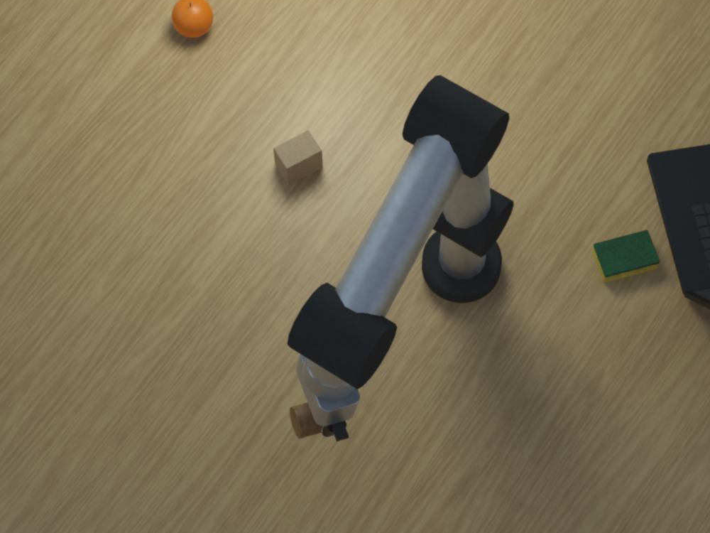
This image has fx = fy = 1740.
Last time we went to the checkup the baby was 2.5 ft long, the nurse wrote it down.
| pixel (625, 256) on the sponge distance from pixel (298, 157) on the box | 1.7 ft |
